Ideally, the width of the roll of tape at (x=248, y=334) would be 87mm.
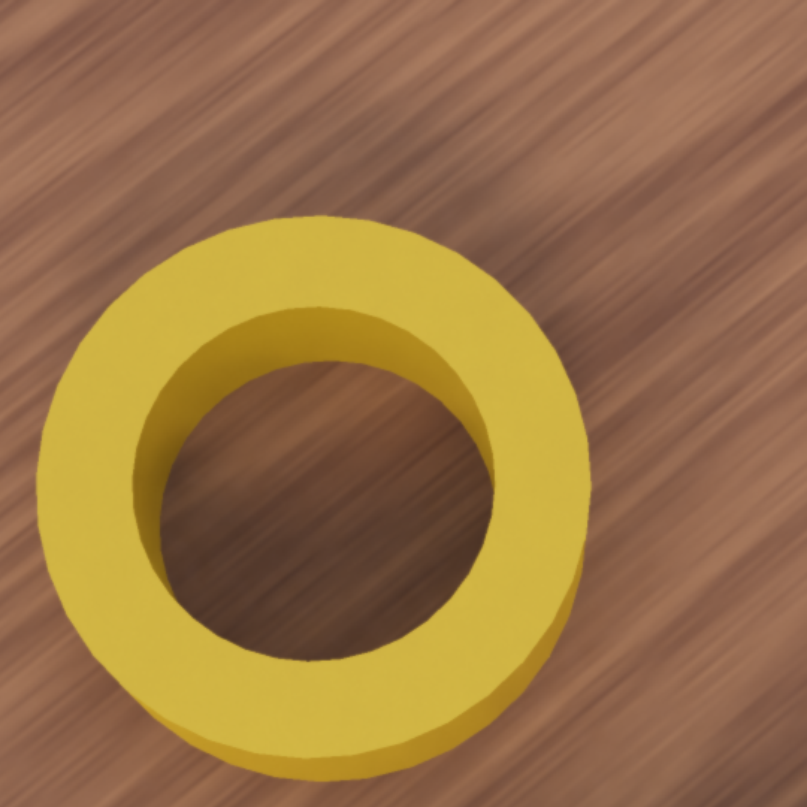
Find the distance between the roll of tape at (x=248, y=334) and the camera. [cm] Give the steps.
Real size ≈ 5.0 cm
Opposite edges: (121, 295), (519, 693)
Size in pixels = √((519 - 121)² + (693 - 295)²) = 563 px
Focal length ≈ 2810 px
Depth = focal length · real size / size in pixels = 2810 · 5.0 / 563 = 25.0 cm
